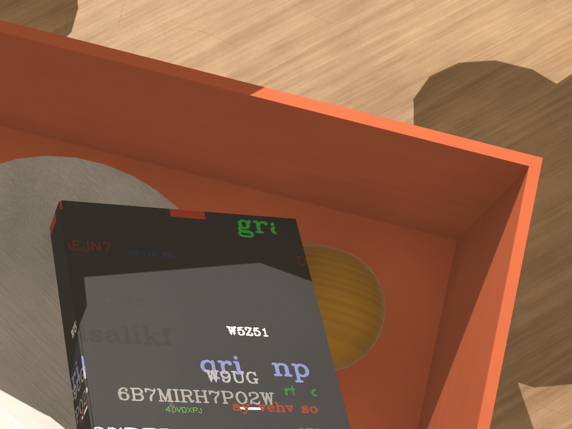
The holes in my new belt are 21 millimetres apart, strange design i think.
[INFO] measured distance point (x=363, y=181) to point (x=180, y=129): 102 millimetres
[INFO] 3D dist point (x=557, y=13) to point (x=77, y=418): 412 millimetres
